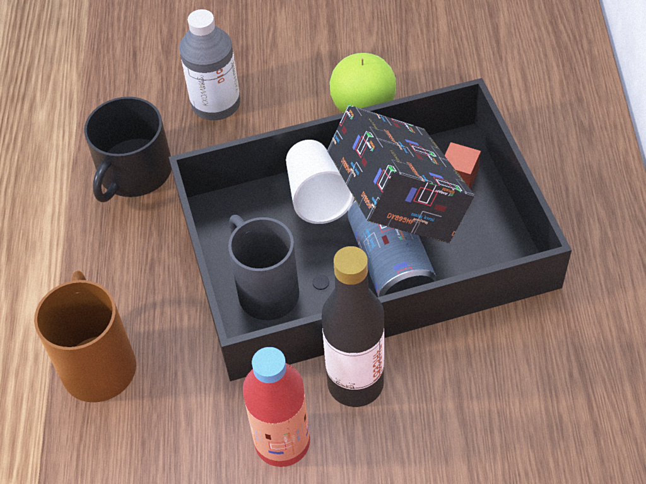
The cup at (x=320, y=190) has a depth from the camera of 129 centimetres.
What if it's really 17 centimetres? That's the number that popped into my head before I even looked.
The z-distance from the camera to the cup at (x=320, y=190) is 129 centimetres.
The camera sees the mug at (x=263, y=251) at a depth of 122 centimetres.
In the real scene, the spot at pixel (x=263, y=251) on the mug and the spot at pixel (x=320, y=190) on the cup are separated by 11 centimetres, point to point.
